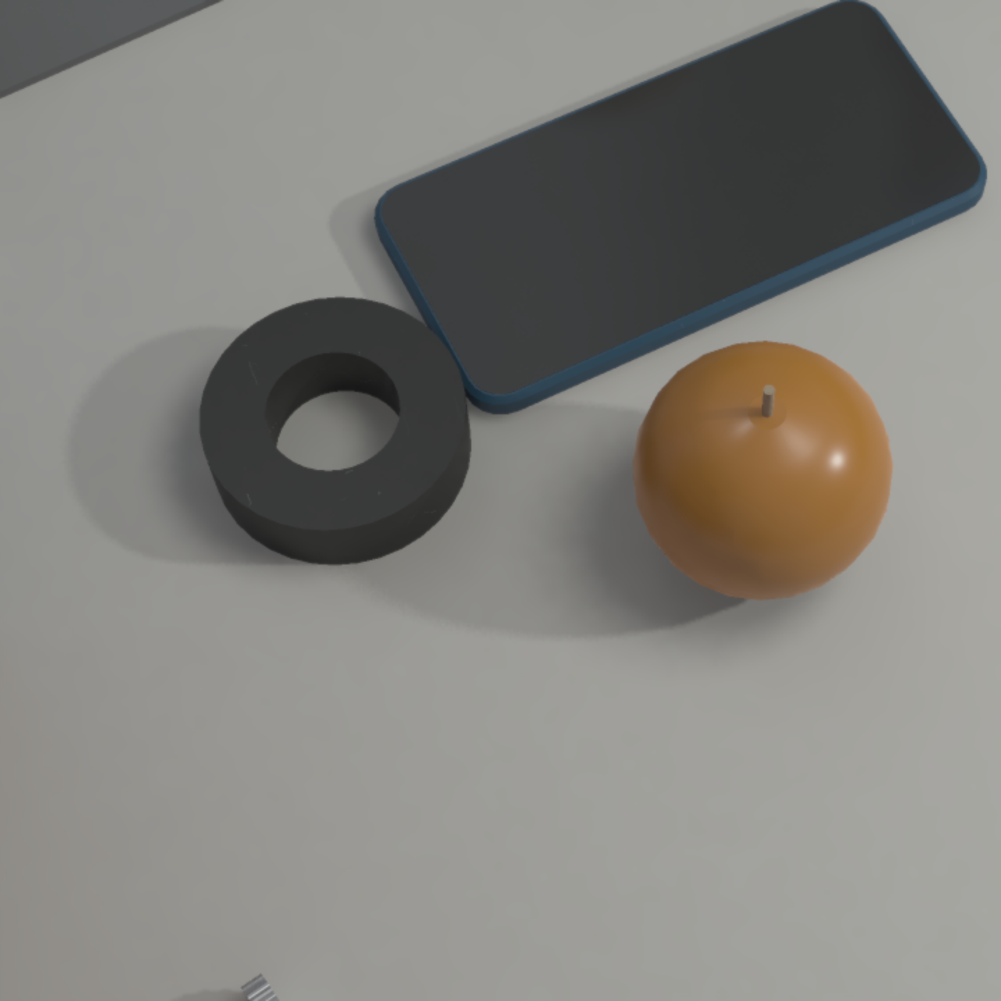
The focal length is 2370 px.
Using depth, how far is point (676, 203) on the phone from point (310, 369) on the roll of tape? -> Roughly 10.3 cm
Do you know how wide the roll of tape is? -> Roughly 6.2 cm
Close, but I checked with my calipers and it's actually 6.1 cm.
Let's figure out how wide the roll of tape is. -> 6.1 cm
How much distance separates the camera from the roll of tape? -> Roughly 56.4 cm
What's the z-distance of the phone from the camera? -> Roughly 59.2 cm
